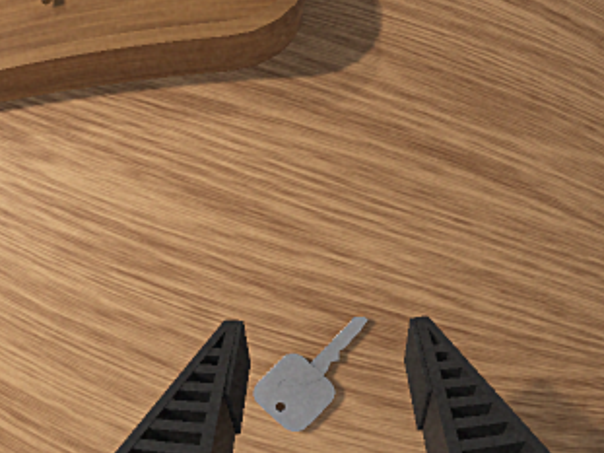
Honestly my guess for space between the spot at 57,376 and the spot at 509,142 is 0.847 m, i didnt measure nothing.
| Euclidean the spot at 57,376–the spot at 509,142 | 0.239 m |
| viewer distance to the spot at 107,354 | 0.176 m |
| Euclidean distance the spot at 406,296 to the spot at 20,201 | 0.183 m |
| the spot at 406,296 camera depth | 0.187 m |
